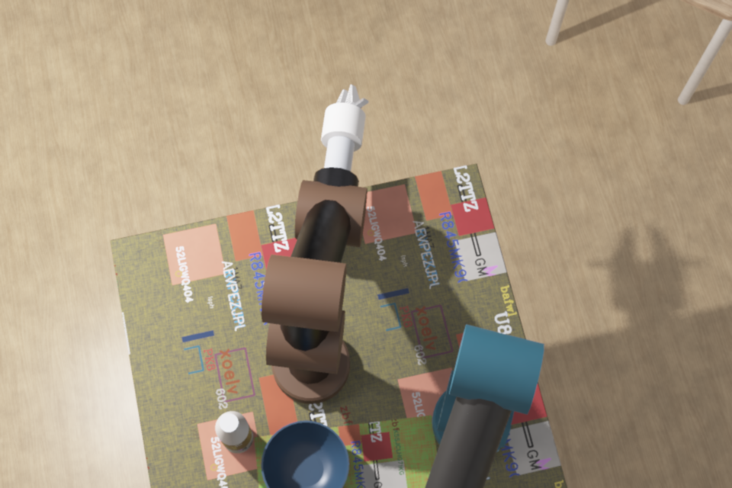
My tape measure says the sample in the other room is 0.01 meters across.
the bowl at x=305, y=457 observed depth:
2 meters
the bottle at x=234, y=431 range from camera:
1.89 meters
